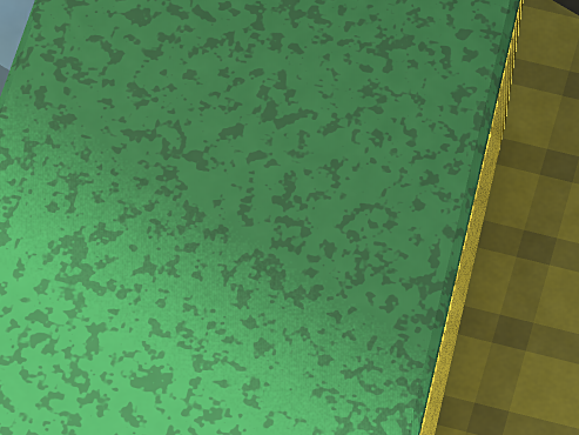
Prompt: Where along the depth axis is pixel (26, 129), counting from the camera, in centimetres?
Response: 34.8 cm

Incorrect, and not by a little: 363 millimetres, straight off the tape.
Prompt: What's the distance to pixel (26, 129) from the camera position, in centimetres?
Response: 36.3 cm

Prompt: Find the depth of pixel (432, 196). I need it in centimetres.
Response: 35.9 cm

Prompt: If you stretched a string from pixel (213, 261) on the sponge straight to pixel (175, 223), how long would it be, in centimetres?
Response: 0.7 cm

